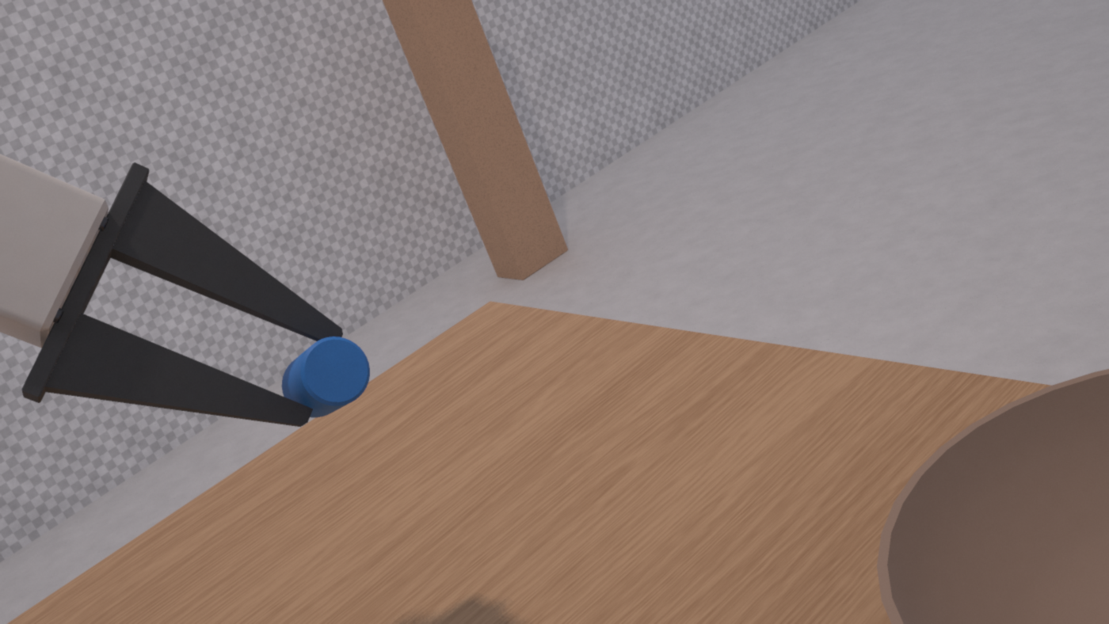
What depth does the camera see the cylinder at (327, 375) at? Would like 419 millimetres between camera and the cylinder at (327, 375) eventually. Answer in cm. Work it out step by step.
Real size ~ 2.9 cm
Opposite edges: (298, 401), (361, 349)
Size in the image = sqrt((361 - 298)**2 + (401 - 349)**2) = 82 px
Focal length ~ 1160 px
Distance from the camera = focal length * real size / size in the image = 1160 * 2.9 / 82 = 41.0 cm
